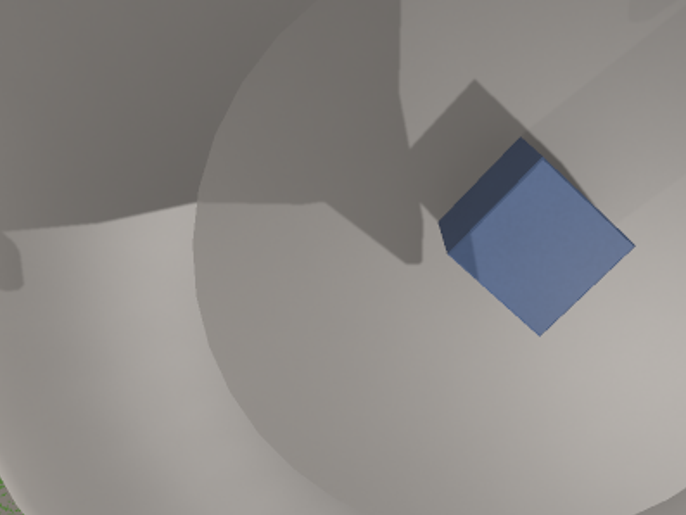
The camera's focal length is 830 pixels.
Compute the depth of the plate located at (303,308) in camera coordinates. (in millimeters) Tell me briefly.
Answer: It's roughly 155mm from the lens.
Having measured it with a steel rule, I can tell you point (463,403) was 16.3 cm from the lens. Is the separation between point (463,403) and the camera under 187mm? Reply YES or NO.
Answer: YES
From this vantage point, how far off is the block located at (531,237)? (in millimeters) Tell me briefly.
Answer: The depth is 131mm.
